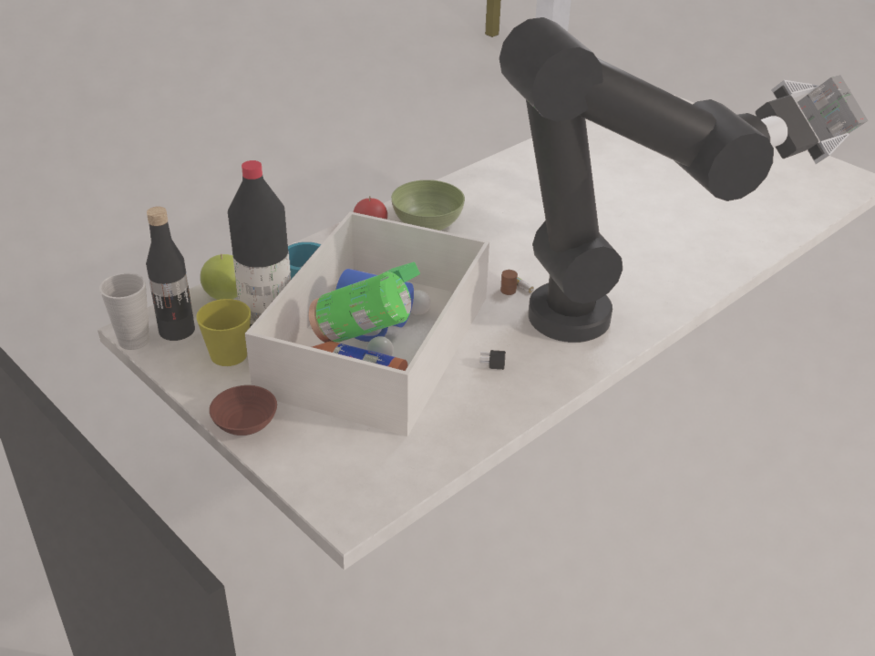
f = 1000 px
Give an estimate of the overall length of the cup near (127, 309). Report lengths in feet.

0.4ft

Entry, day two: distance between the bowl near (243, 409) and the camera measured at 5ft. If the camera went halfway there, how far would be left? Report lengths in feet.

2.5ft

